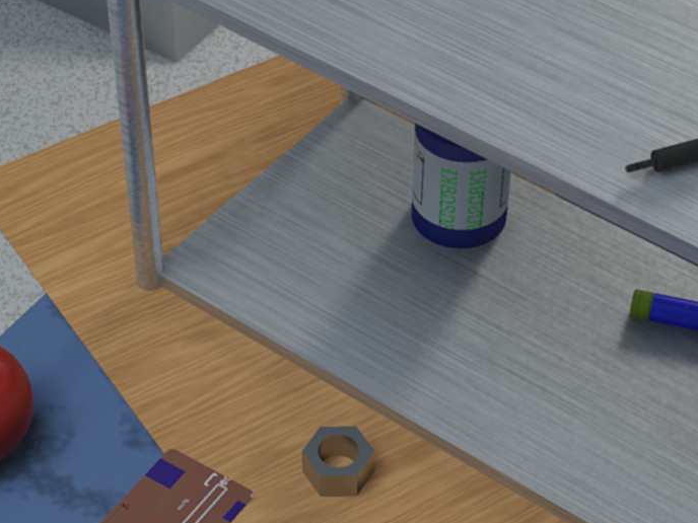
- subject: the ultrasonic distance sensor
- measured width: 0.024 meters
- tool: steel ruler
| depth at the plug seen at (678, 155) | 0.831 meters |
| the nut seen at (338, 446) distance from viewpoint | 1.002 meters |
